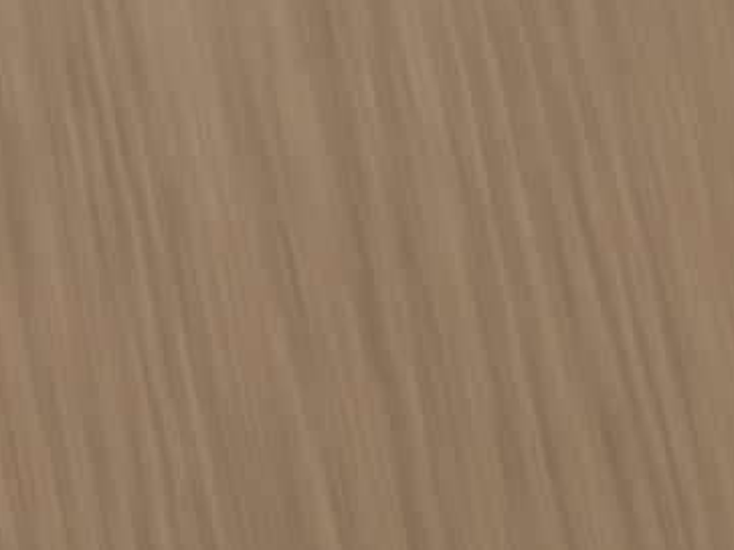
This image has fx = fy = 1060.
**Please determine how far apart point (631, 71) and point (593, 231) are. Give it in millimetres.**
40 millimeters.

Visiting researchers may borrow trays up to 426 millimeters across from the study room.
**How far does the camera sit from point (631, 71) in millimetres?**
259 millimeters.

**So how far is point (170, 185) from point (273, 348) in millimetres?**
46 millimeters.

